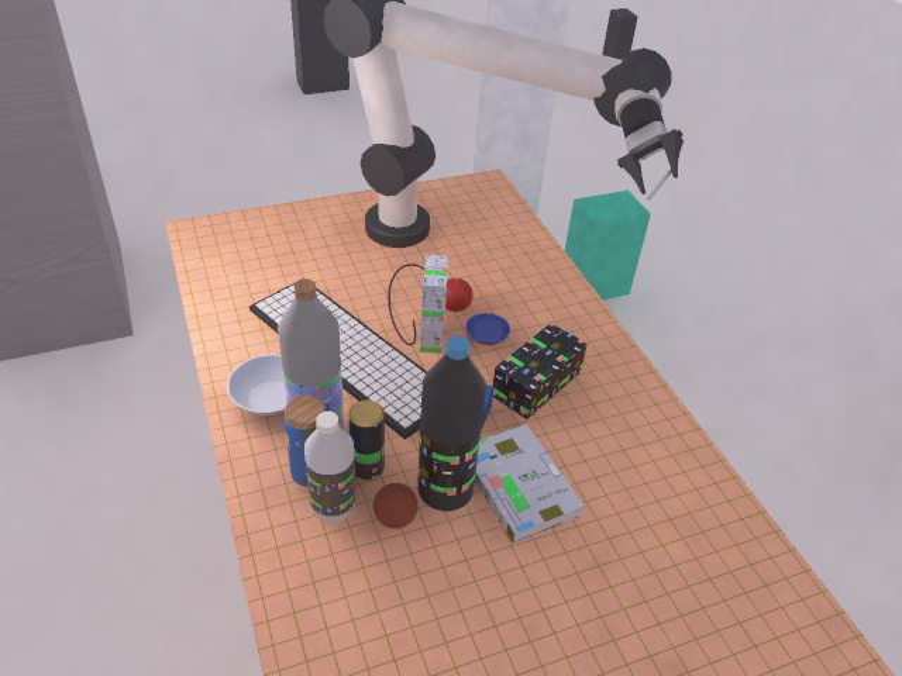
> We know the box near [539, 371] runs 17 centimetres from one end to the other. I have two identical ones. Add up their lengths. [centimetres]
34
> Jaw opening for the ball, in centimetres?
6
